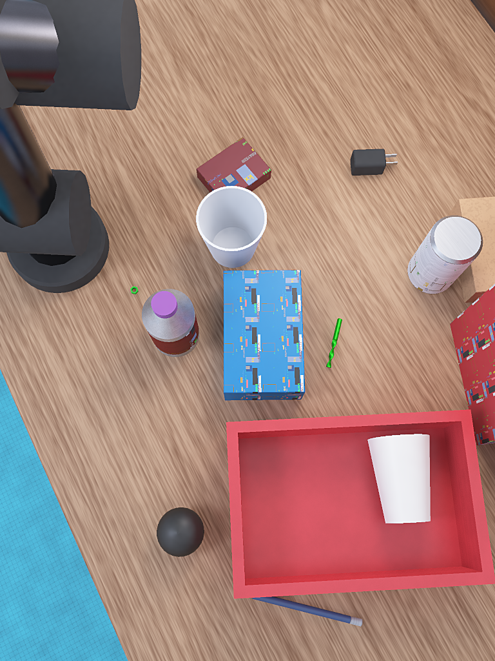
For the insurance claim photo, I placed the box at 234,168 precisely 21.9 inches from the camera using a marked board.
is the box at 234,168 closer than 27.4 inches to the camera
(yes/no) yes
